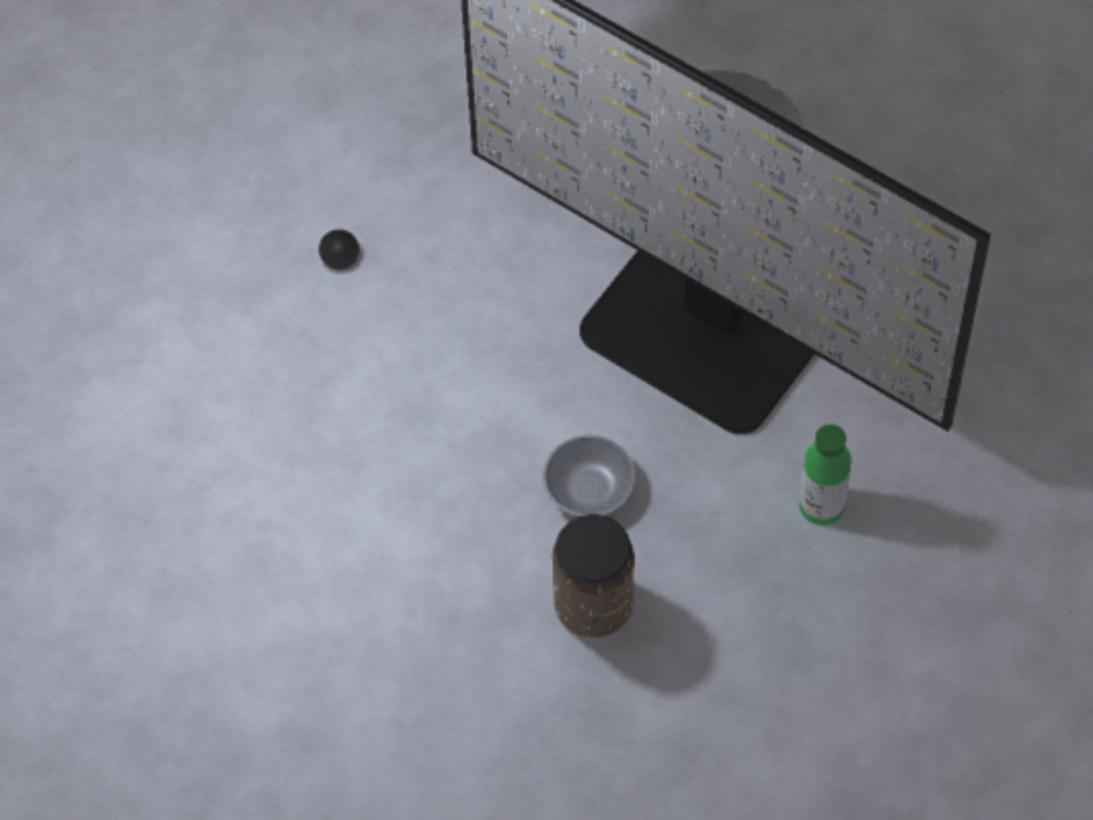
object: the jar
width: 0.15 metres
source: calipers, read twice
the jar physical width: 0.15 metres.
